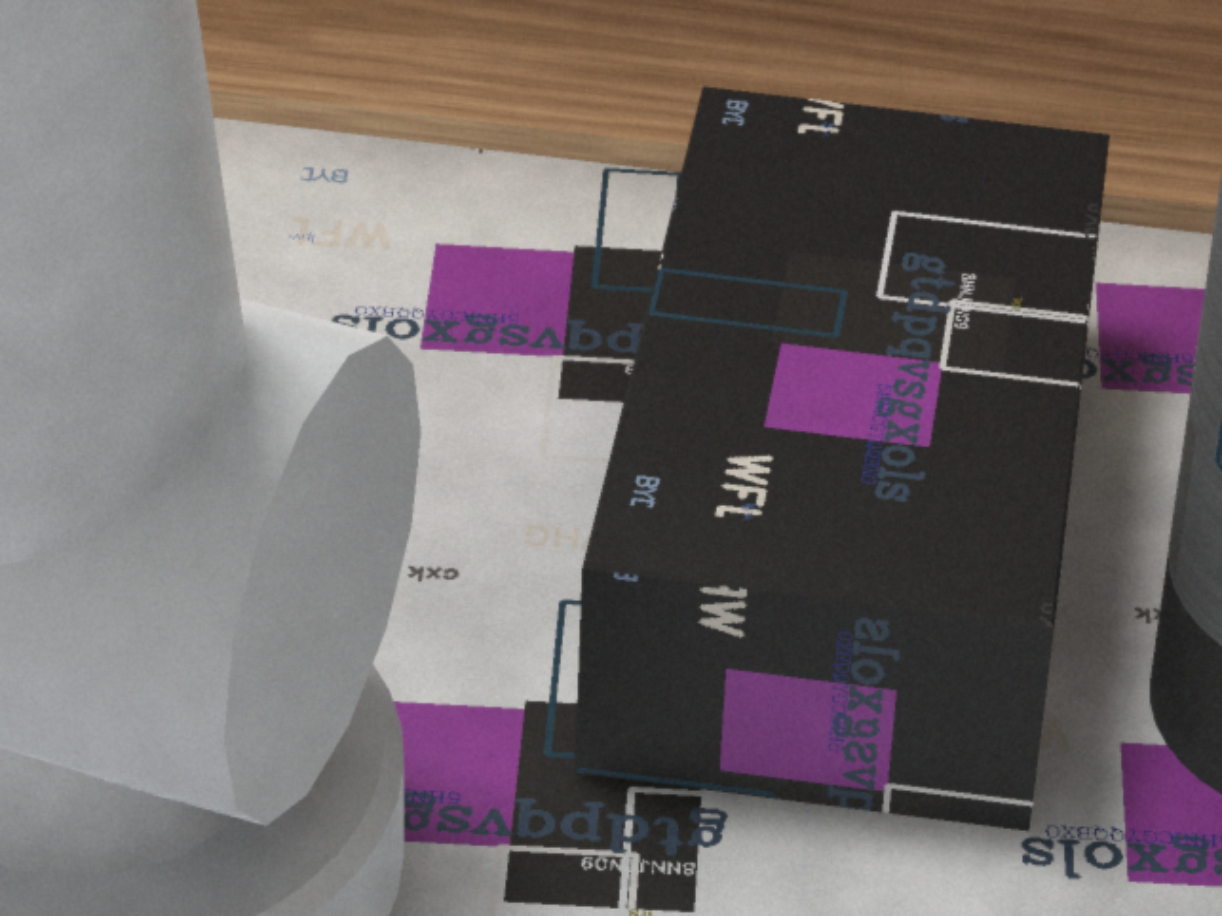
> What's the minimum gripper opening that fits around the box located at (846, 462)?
98 mm
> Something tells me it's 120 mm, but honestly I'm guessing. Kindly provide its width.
98 mm
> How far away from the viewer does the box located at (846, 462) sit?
925 mm
